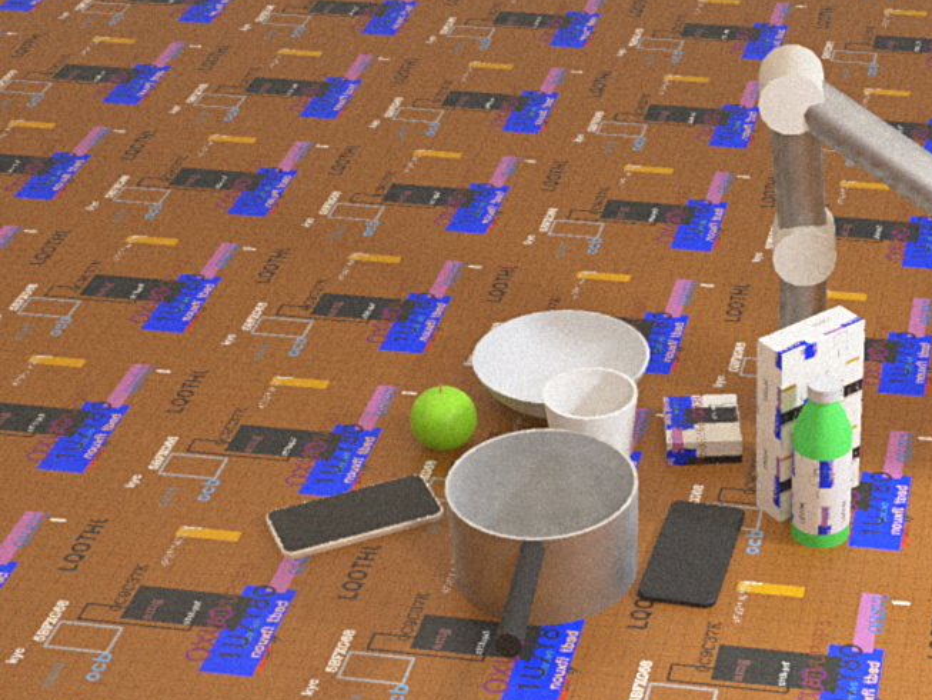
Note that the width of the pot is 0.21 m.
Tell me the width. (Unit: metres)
0.21 m
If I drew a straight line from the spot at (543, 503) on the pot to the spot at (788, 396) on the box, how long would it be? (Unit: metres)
0.34 m
